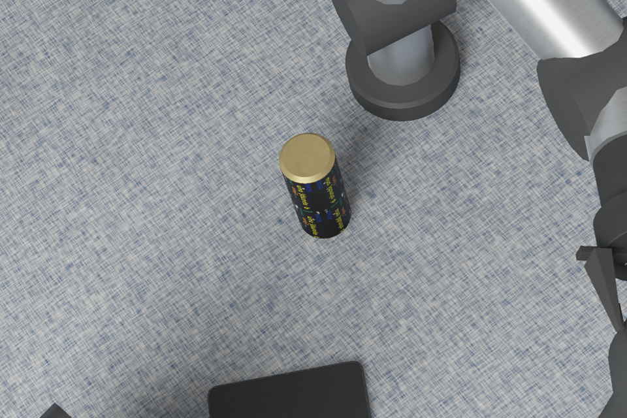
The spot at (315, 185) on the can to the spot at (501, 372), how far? 0.25 m
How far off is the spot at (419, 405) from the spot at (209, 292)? 0.24 m
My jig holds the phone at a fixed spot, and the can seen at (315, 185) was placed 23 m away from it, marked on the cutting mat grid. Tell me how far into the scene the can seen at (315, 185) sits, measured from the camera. That 23 m doesn't fit this picture. I'd estimate 1.45 m.
